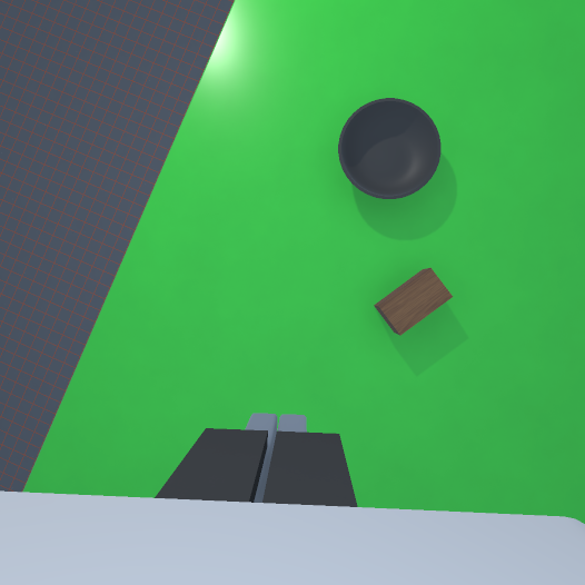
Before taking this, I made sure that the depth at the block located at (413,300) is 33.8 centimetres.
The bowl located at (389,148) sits 36.1 centimetres from the camera.
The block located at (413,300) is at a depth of 33.8 centimetres.
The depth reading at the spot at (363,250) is 36.6 centimetres.
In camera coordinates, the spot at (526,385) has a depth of 35.8 centimetres.
